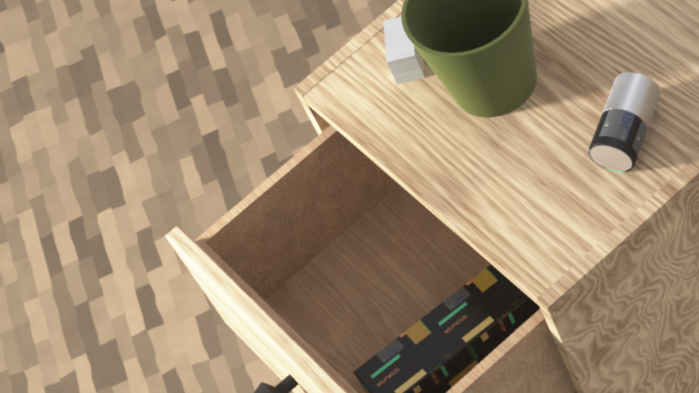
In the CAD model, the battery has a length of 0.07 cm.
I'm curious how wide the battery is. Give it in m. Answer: approx. 0.03 m
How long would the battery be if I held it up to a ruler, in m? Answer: I think there's been a mix-up: it looks like 0.07 m, not 0.07 cm.
